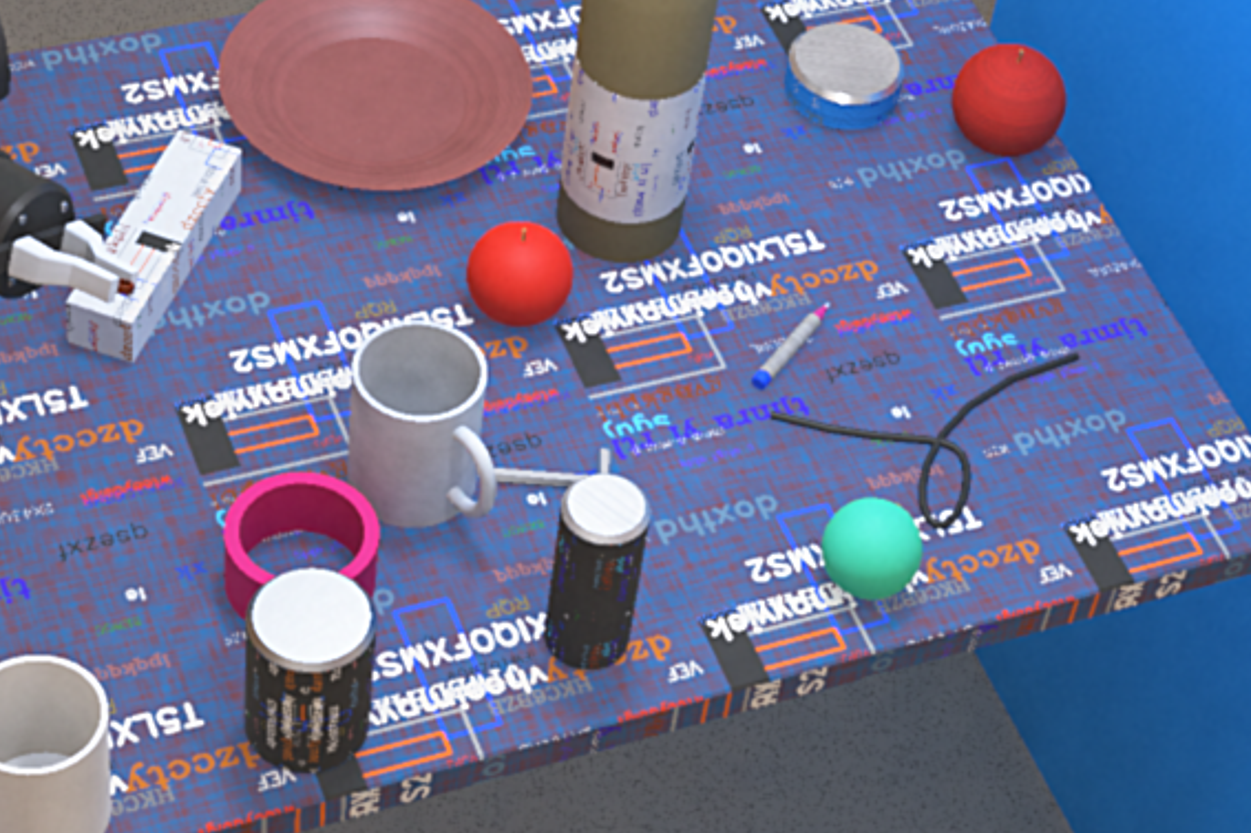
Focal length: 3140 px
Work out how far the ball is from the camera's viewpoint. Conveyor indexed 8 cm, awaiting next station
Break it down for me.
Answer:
Physical span ≈ 6.1 cm
Opposite edges: (823, 549), (920, 549)
Apparent span = 920 - 823 = 97 px
Distance = focal length · physical span / apparent span = 3140 · 6.1 / 97 = 197.5 cm
